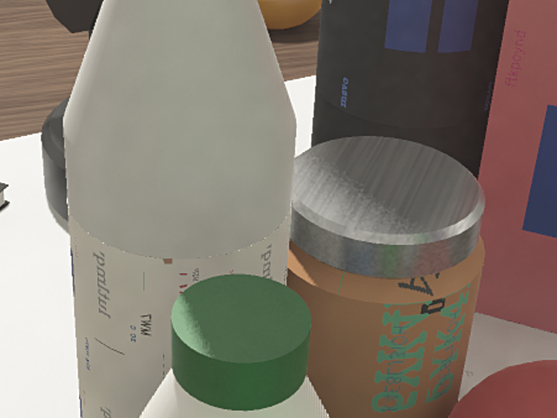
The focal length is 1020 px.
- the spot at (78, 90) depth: 10 in.
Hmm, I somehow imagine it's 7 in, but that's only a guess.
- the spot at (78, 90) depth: 10 in.
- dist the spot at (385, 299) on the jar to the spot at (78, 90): 4 in.
